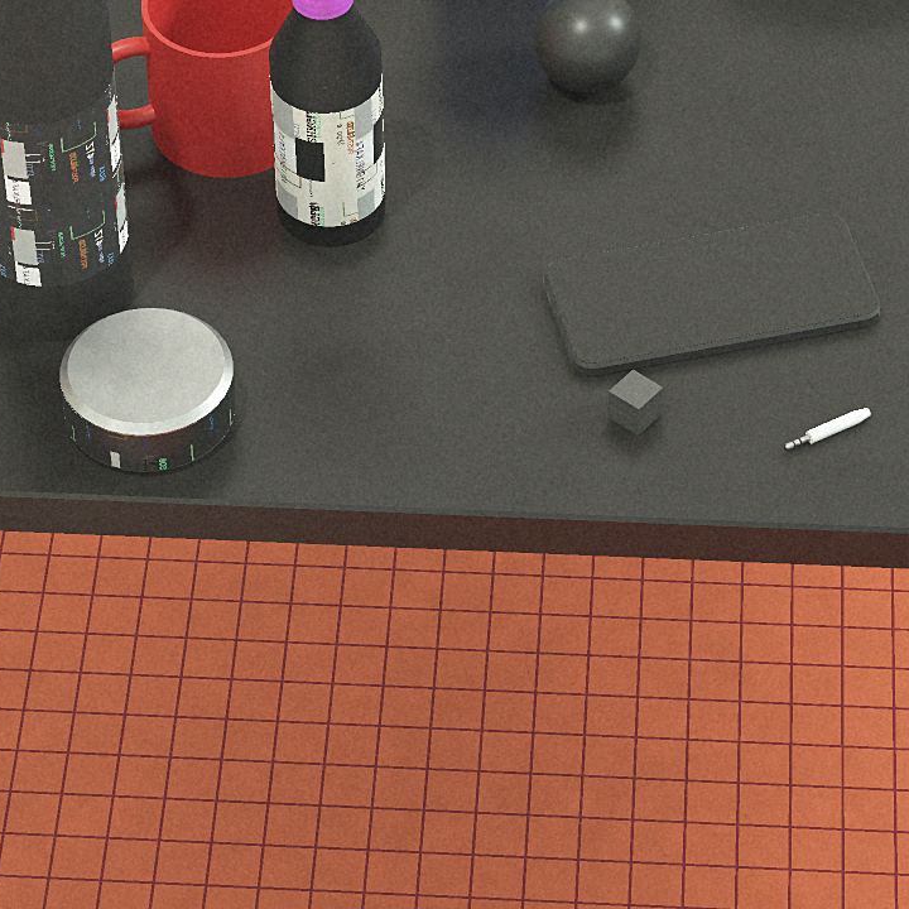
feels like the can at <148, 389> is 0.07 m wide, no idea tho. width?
Edge to edge, the can at <148, 389> spans 0.08 m.

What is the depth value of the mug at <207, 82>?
The distance between the lens and the mug at <207, 82> is 2.11 m.

